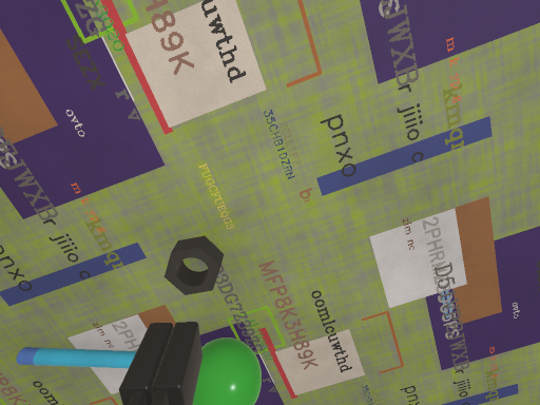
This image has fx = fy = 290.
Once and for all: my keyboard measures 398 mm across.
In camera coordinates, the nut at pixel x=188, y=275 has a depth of 196 mm.
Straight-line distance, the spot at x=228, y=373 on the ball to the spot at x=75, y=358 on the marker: 122 mm.
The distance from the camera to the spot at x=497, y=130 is 178 mm.
